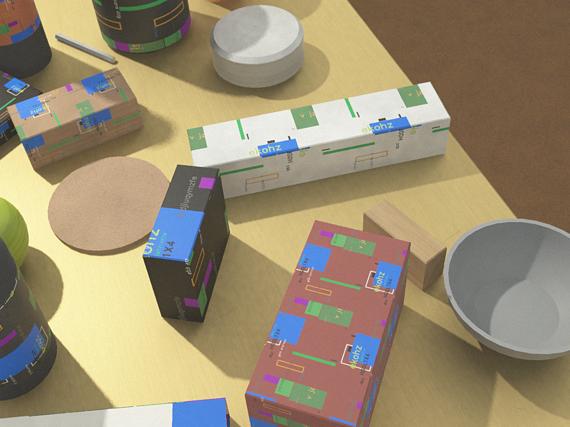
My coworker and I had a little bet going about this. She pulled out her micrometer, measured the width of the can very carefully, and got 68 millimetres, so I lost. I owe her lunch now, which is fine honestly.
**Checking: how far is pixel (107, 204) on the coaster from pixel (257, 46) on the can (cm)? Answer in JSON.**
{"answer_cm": 16.1}

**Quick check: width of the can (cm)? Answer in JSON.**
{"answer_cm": 6.8}

